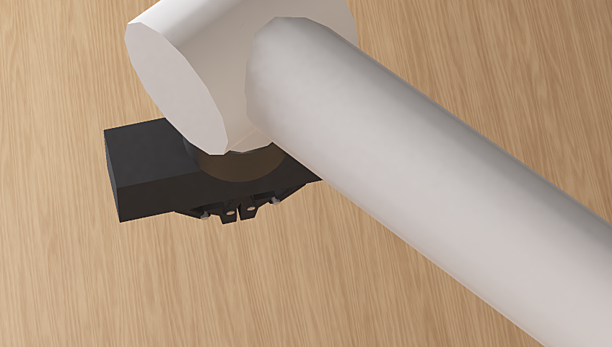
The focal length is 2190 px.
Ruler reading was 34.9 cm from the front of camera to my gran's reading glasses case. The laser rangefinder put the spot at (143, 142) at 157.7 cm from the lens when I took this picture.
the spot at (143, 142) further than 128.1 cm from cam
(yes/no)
yes
